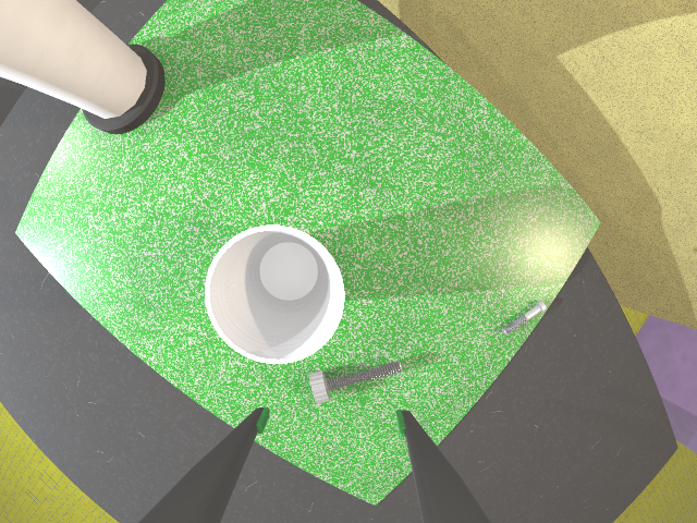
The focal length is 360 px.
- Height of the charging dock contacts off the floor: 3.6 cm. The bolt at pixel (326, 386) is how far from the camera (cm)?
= 30.6
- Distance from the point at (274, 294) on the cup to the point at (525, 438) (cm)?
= 33.2
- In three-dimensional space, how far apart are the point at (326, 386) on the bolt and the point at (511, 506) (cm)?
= 32.7
